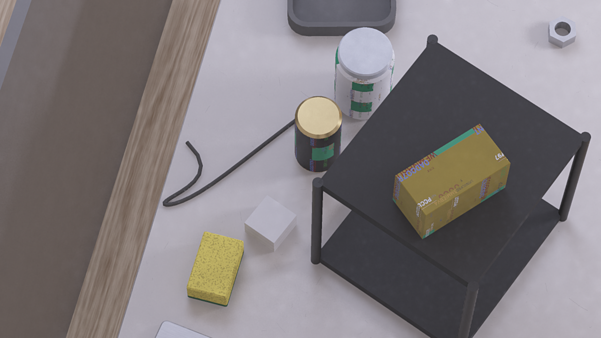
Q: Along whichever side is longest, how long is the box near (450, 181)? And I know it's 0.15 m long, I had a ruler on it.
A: 0.15 m
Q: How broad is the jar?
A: 0.08 m
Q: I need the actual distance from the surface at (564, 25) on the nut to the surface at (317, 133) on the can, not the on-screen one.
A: 0.45 m
